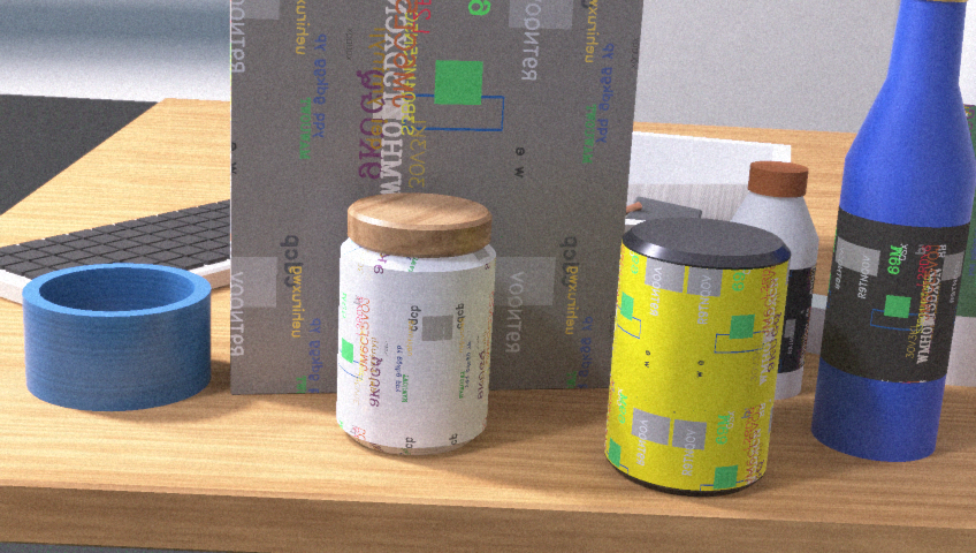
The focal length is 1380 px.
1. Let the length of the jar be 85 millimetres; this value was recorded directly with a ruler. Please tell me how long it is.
85 millimetres
